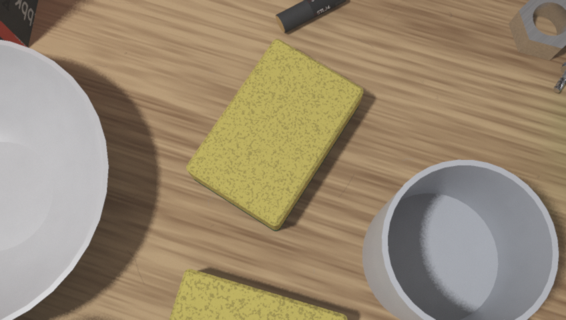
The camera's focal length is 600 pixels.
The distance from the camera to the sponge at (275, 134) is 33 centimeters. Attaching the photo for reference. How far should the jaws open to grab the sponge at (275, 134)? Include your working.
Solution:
Depth = 33.0 cm (from the question)
Opposite edges: (229, 103), (322, 162)
Size in the image = √((322 - 229)² + (162 - 103)²) = 110 px
True size = depth · size in the image / focal length = 33.0 · 110 / 600 = 6.0 cm
